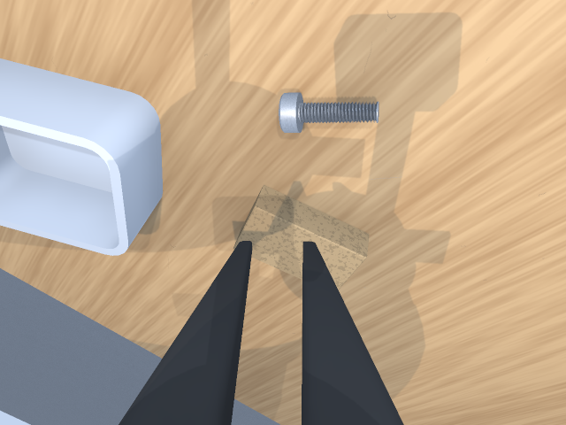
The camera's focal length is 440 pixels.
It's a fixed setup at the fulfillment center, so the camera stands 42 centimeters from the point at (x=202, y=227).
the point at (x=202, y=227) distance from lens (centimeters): 42
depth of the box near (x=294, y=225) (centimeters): 35
